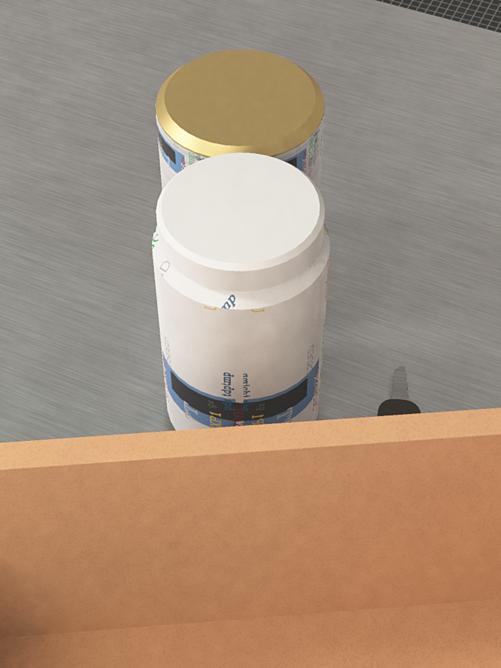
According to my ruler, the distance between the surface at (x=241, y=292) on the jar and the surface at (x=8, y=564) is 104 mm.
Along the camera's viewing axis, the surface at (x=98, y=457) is 313 mm out.
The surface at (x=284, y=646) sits 379 mm from the camera.
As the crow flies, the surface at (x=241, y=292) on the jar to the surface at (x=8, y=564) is 104 mm.
